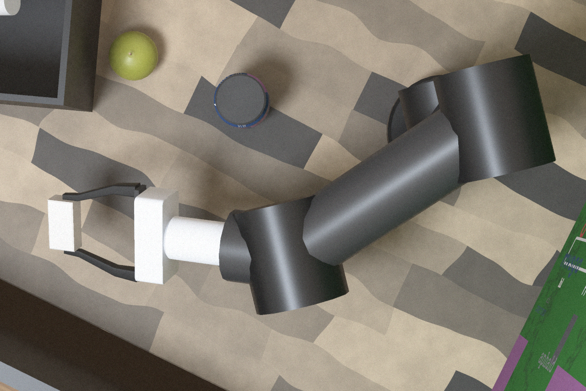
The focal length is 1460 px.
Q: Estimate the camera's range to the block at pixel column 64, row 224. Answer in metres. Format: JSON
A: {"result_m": 1.68}
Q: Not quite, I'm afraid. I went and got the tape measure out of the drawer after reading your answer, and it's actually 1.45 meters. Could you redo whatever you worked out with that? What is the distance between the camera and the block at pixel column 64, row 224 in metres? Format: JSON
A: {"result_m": 1.45}
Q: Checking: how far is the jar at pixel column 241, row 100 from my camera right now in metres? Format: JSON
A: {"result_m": 1.48}
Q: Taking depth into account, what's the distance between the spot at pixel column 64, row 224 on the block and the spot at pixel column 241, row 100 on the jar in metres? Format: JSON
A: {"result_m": 0.22}
